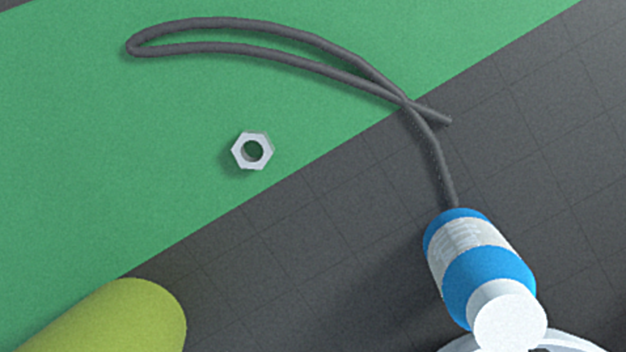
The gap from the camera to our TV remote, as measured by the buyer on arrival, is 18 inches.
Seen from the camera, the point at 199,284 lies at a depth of 11.9 inches.
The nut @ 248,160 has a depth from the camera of 10.7 inches.
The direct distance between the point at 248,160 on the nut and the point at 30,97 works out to 4.7 inches.
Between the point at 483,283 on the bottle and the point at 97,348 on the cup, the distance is 6.7 inches.
